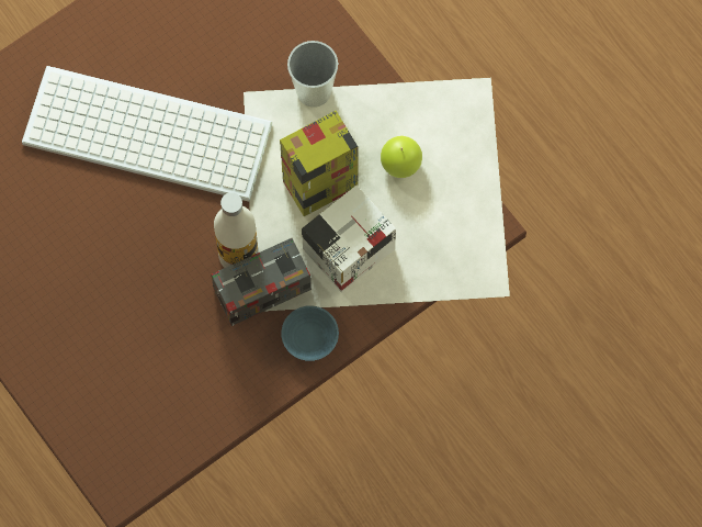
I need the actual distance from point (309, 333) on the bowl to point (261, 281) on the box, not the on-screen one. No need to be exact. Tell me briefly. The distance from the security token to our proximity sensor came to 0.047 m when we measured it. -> About 0.1 m.
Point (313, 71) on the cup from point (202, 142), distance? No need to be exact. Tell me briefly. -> ~0.2 m
